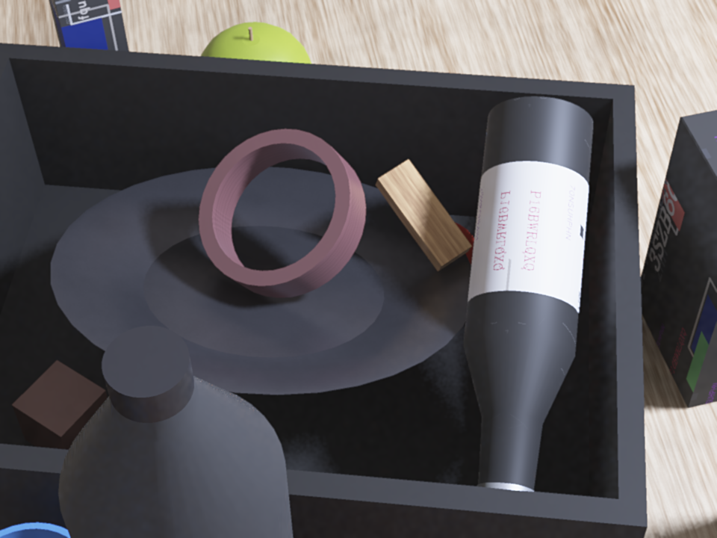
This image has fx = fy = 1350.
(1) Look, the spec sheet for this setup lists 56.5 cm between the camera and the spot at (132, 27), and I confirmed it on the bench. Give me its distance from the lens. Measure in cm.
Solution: 56.5
